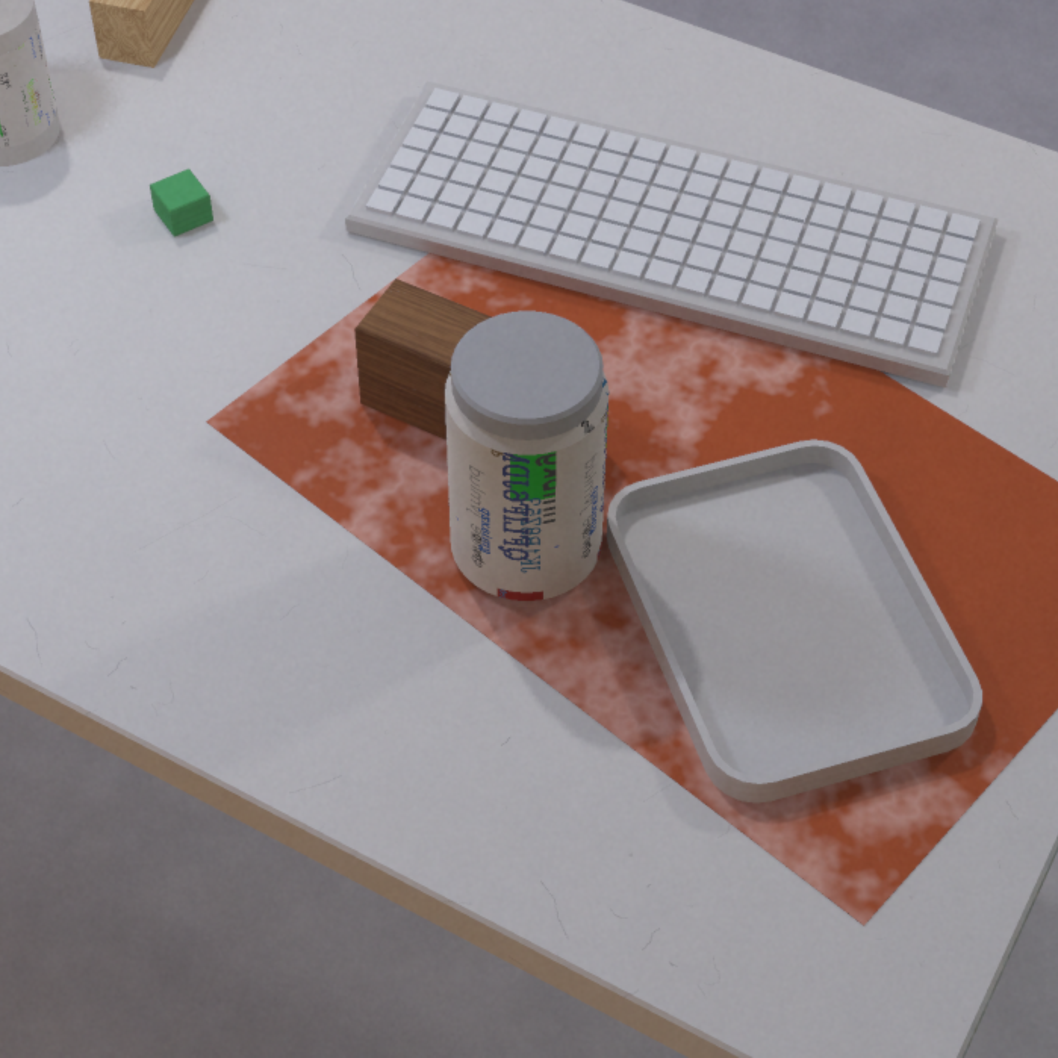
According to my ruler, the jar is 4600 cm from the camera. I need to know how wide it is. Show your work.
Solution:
4600 cm can't be right, so I'll go by the picture.
Distance from the camera: about 104.5 cm
Opposite edges: (448, 455), (604, 455)
Size in pixels = 604 - 448 = 156 px
Focal length: about 2190 px
Physical size = distance from the camera * size in pixels / focal length = 104.5 * 156 / 2190 = 7.4 cm
